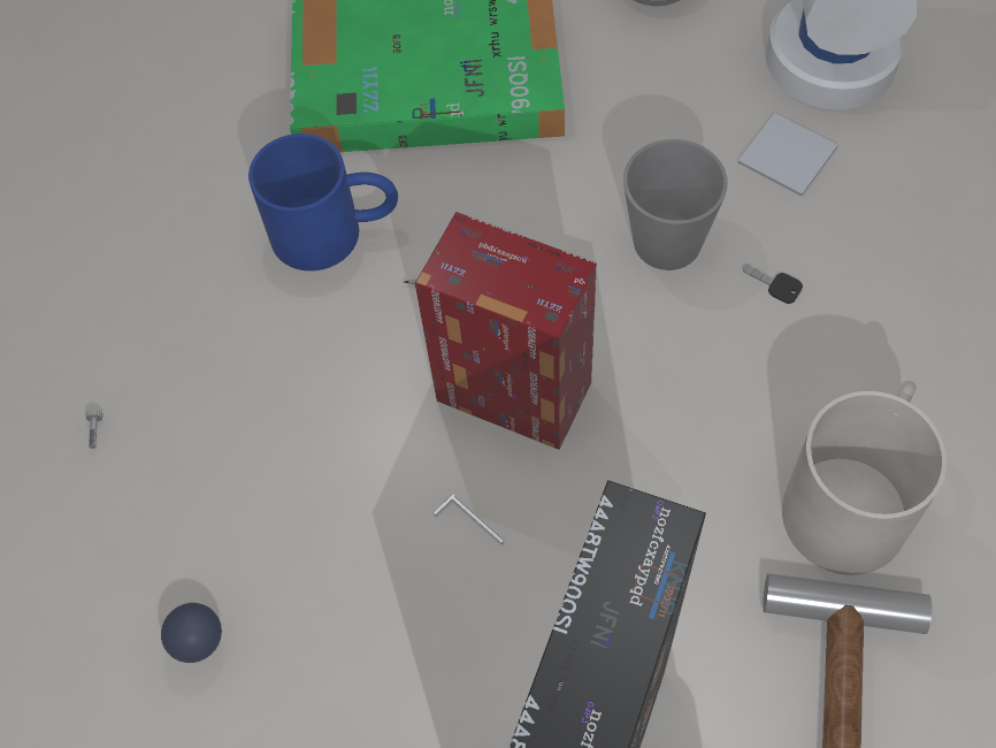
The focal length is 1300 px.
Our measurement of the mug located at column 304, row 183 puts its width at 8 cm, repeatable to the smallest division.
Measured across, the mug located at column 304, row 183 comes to 8 cm.
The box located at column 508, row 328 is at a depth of 65 cm.
